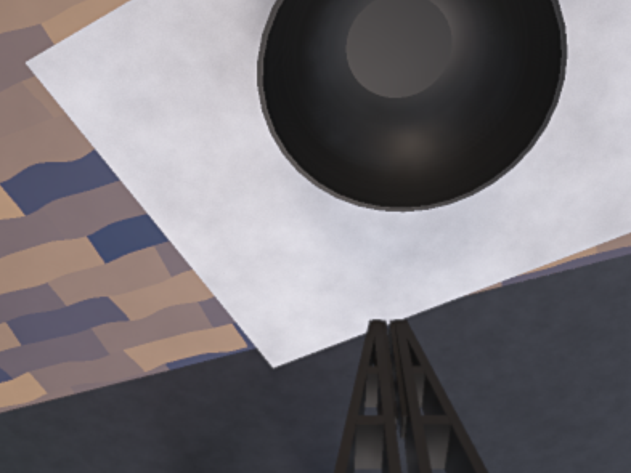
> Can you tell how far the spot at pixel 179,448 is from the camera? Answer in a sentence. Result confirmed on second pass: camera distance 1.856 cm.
I think there's been a mix-up: it looks like 1.856 metres, not 1.856 cm.
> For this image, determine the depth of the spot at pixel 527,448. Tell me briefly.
Roughly 1.843 metres from the viewpoint.
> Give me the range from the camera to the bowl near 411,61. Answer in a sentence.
I'd say 0.368 metres.
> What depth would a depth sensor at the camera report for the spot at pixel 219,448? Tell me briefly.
1.855 metres or so.
